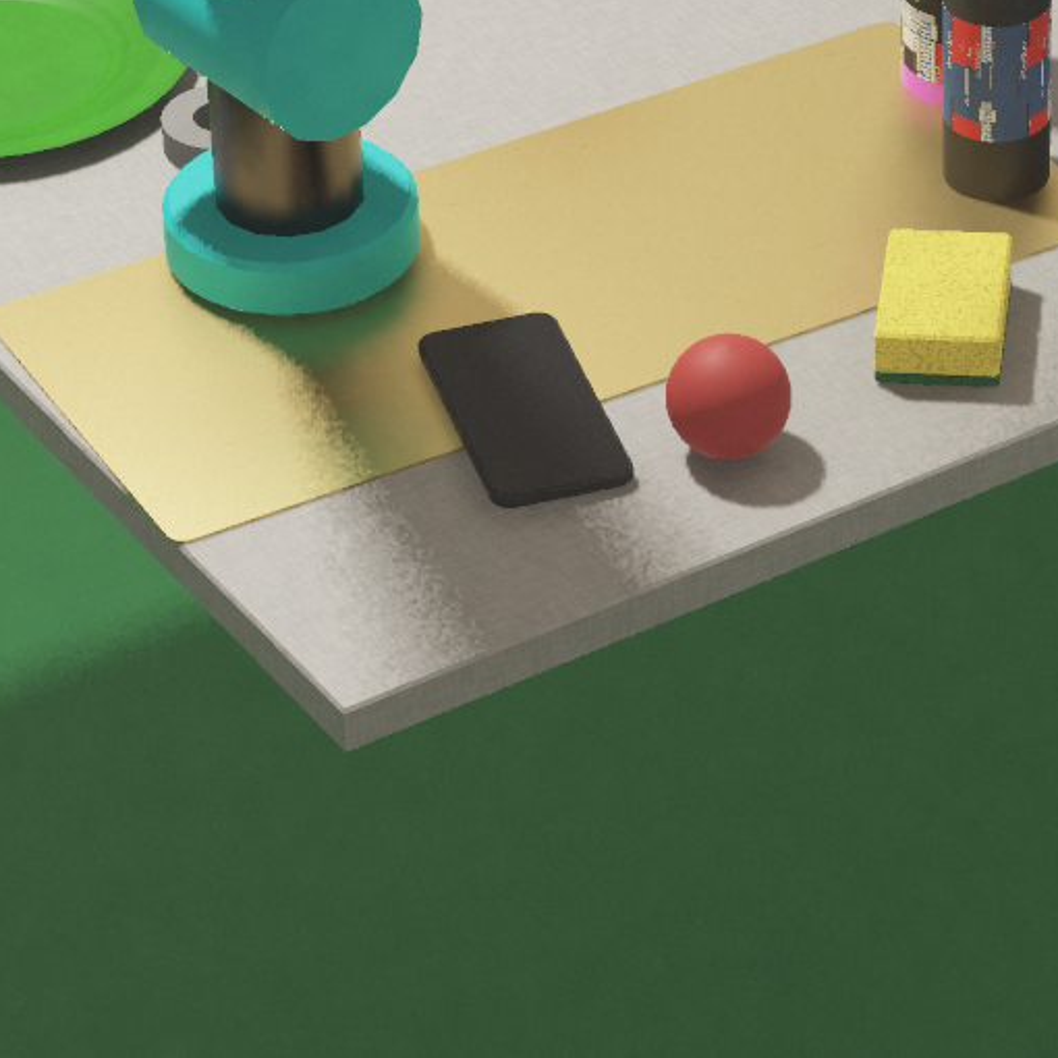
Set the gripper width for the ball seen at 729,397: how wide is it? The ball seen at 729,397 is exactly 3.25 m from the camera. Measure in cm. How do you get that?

Depth = 325.0 cm (given)
Endpoints: (666, 397), (791, 397)
Size in pixels = 791 - 666 = 125 px
Focal length ≈ 6770 px
True size = depth * size in pixels / focal length = 325.0 * 125 / 6770 = 6.0 cm
